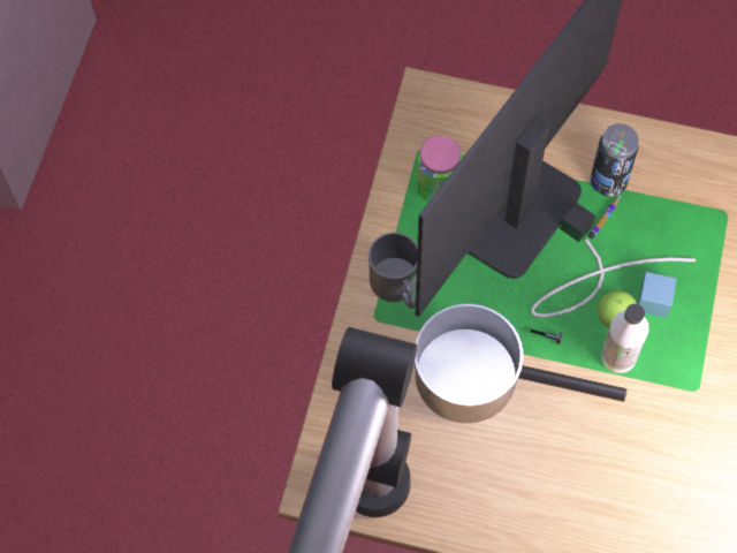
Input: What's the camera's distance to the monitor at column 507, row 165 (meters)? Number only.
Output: 2.34
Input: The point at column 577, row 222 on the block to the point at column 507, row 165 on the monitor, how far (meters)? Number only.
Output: 0.23
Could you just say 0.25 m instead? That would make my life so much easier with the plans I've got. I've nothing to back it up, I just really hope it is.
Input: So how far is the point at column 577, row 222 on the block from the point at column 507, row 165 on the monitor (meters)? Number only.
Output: 0.23
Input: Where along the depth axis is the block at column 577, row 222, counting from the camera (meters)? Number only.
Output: 2.51
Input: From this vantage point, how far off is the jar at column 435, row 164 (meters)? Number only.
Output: 2.47
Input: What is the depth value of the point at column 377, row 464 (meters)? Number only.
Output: 2.18
